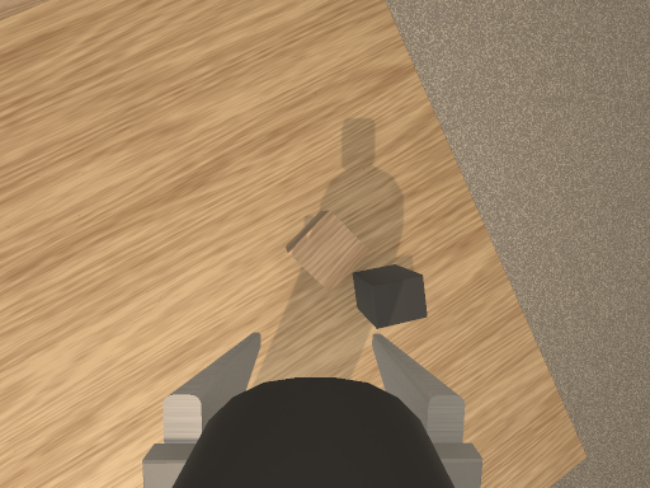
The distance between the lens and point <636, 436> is 1757 mm.
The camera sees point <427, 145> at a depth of 337 mm.
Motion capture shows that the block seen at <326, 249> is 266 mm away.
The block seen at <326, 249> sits 266 mm from the camera.
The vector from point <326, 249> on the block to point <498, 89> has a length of 1575 mm.
